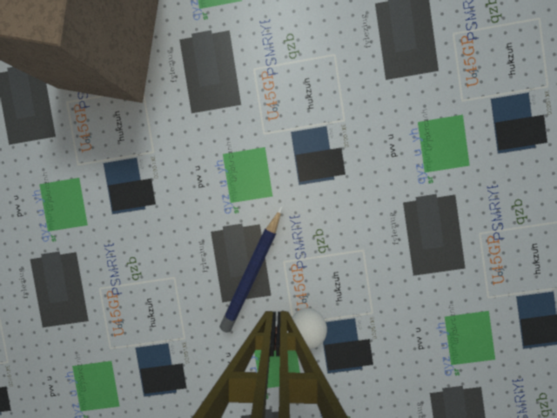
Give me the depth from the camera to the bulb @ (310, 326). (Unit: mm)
170 mm
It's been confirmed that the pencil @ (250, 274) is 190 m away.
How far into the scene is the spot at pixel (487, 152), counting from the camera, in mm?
187 mm
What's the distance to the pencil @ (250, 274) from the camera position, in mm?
That 190 m doesn't fit this picture. I'd estimate 187 mm.
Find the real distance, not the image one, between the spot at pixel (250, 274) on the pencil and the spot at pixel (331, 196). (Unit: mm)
90 mm
